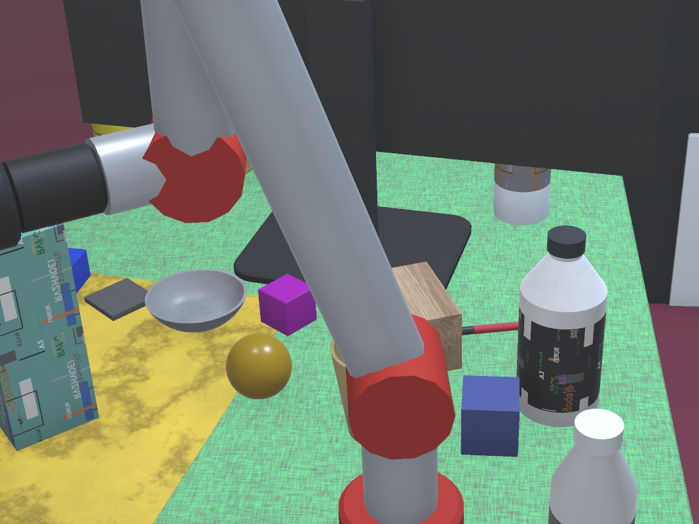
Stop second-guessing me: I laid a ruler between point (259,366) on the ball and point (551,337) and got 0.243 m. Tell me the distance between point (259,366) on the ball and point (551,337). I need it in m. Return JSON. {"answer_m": 0.243}
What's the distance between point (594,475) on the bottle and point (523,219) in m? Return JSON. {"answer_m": 0.577}
